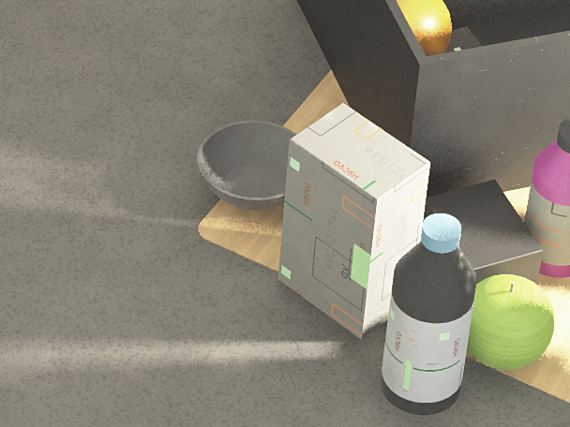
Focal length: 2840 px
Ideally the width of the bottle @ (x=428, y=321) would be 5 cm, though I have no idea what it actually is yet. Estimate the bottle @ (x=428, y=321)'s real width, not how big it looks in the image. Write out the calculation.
Distance ~ 221.0 cm
Endpoints: (389, 308), (470, 319)
Size in the image = sqrt((470 - 389)**2 + (319 - 308)**2) = 82 px
Real size = distance * size in the image / focal length = 221.0 * 82 / 2840 = 6.4 cm
